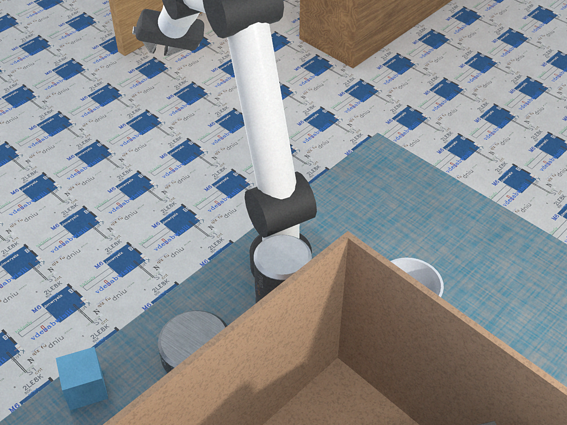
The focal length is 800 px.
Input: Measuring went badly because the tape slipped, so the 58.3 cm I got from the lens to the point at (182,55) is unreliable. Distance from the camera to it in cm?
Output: about 240.3 cm
